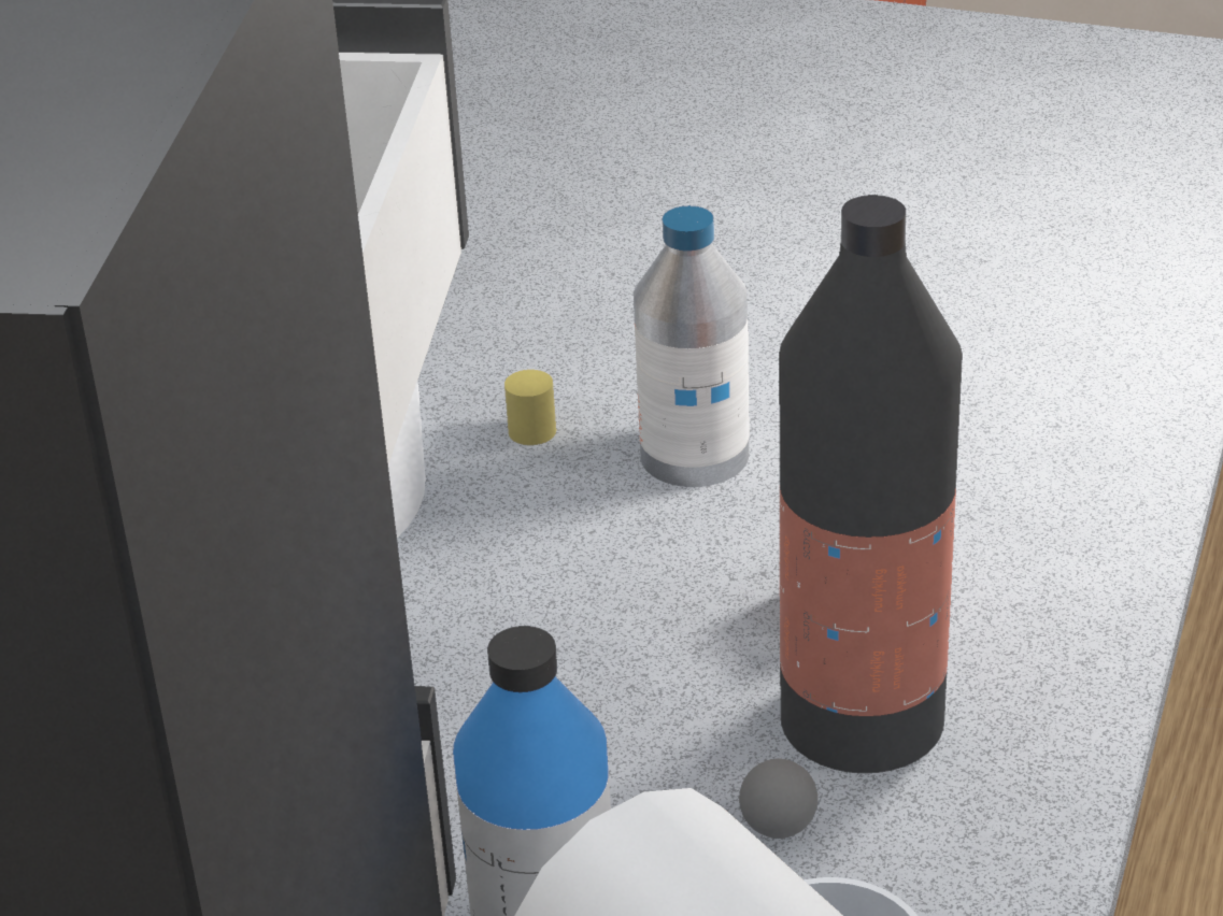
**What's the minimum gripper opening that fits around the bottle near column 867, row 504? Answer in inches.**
3.4 inches

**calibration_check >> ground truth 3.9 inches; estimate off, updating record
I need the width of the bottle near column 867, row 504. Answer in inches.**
3.9 inches

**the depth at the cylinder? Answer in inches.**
67.5 inches

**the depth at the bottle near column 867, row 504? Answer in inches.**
52.3 inches

